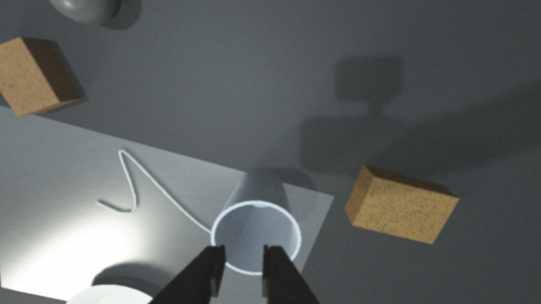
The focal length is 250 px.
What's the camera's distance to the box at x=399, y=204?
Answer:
about 27.5cm
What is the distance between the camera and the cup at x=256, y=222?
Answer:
about 28.9cm
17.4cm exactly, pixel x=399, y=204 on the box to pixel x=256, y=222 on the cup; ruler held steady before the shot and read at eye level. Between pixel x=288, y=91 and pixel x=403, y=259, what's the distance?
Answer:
about 30.5cm
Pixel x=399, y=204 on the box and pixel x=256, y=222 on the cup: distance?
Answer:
17.4cm
